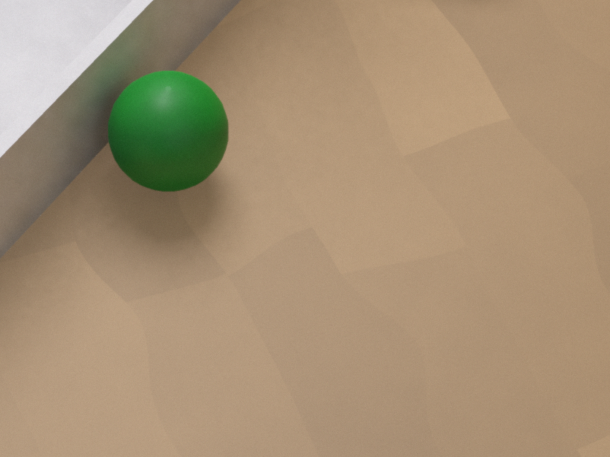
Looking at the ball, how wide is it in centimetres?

Around 3.9 centimetres.

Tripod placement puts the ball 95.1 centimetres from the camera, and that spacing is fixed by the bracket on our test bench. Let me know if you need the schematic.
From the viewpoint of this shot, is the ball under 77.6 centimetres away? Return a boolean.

False

